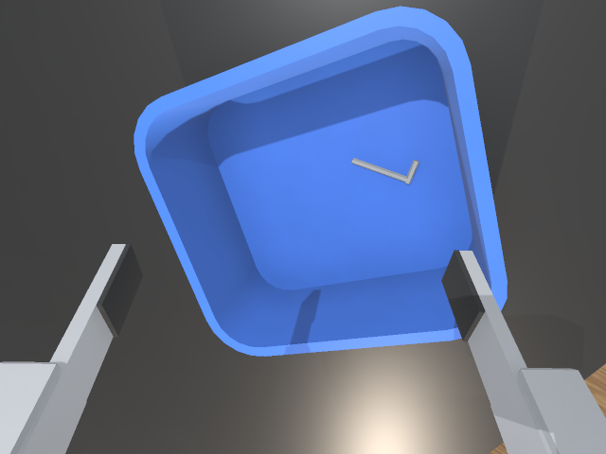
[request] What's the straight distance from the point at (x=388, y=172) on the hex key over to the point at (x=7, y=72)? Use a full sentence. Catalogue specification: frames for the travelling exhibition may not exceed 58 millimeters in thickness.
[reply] In the real scene, the point at (x=388, y=172) on the hex key and the point at (x=7, y=72) are separated by 355 millimeters, point to point.
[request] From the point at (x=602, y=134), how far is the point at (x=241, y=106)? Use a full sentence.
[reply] The 3D distance between the point at (x=602, y=134) and the point at (x=241, y=106) comes to 249 millimeters.
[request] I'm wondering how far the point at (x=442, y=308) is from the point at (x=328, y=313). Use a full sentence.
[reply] Measured in 3D, the distance from the point at (x=328, y=313) to the point at (x=442, y=308) is 84 millimeters.
